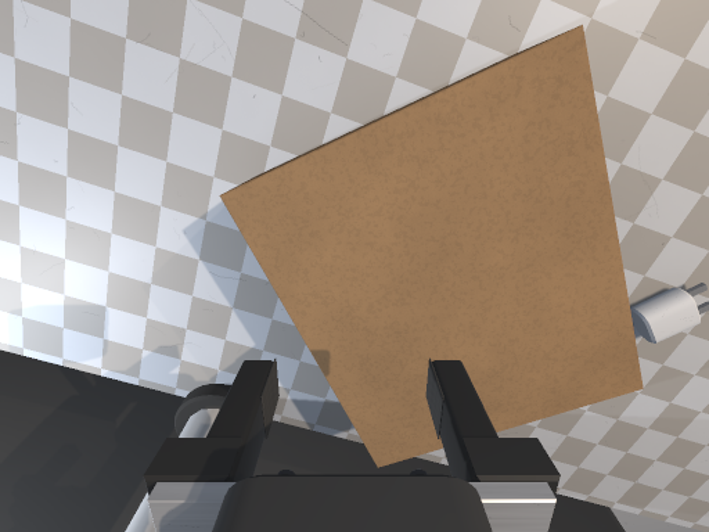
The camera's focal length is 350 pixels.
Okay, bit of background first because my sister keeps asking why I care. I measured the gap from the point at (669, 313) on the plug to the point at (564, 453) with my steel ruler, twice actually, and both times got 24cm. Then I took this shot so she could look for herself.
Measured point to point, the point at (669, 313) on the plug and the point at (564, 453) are 24cm apart.
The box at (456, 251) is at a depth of 26.3cm.
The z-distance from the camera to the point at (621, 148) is 33cm.
